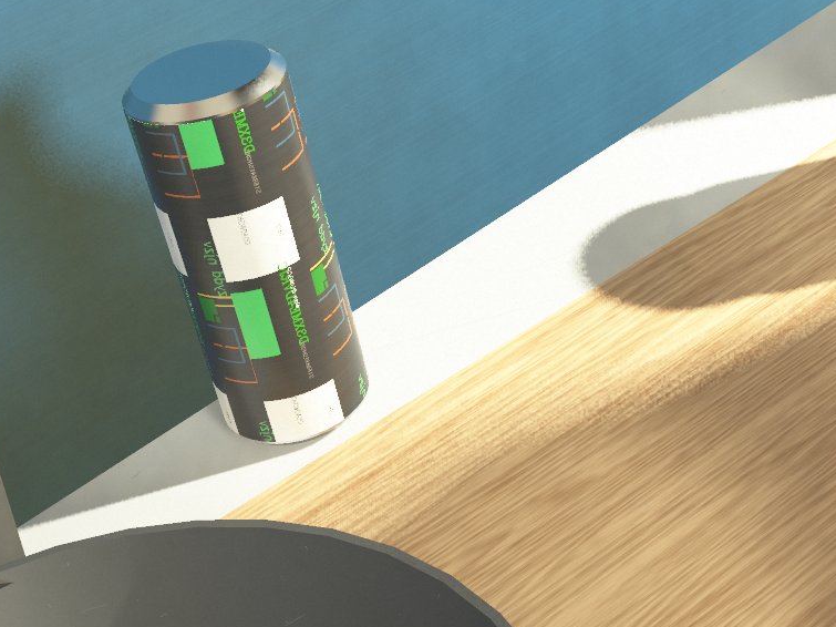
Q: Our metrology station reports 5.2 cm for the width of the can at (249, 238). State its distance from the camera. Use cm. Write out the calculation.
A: Physical span ≈ 5.2 cm (your figure)
Edges: (175, 268), (326, 218)
Span in the image = √((326 - 175)² + (268 - 218)²) = 159 px
Focal length ≈ 1560 px
Depth = focal length × physical span / span in the image = 1560 × 5.2 / 159 = 51.0 cm
